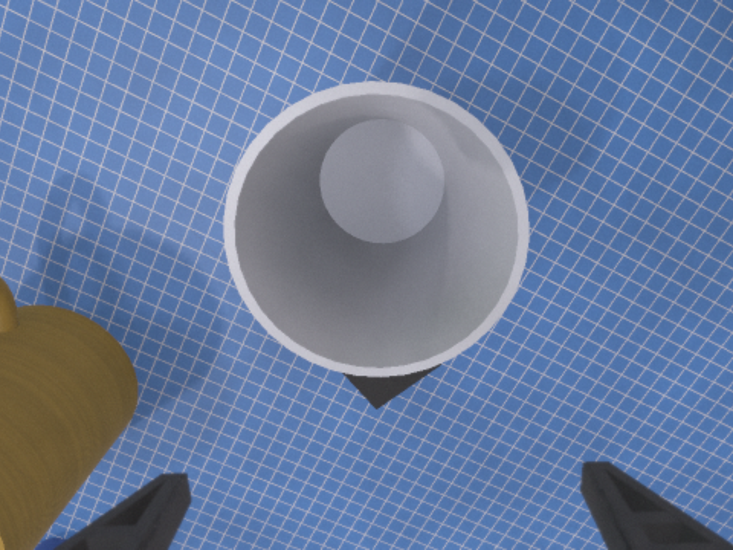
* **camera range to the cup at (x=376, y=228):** 9.6 inches.
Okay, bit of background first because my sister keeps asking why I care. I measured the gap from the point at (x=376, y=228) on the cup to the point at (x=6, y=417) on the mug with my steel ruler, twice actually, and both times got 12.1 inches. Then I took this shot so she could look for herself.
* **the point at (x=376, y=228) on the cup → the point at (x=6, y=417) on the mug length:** 12.1 inches.
